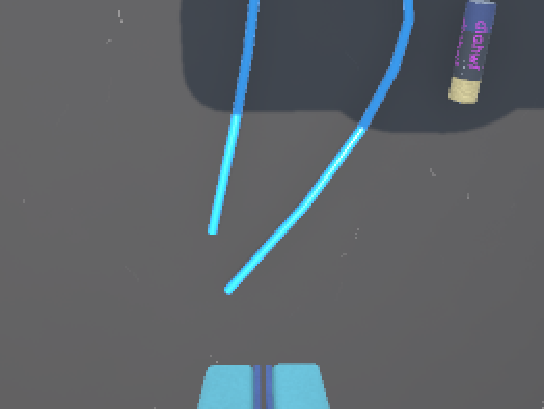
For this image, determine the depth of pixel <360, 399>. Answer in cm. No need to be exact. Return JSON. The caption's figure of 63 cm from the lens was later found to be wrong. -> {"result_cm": 45}
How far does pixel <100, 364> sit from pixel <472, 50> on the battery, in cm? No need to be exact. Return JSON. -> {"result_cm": 29}
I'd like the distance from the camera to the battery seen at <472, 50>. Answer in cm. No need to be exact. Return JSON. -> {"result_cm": 35}
